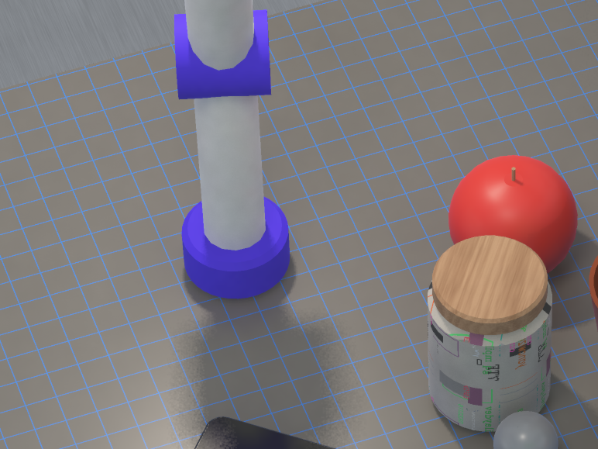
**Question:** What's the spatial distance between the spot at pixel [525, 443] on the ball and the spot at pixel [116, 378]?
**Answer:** 27cm

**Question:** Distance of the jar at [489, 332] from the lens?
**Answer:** 240cm

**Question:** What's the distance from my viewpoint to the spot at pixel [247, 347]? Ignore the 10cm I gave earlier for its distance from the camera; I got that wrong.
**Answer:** 253cm

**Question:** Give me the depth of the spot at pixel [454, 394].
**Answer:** 245cm

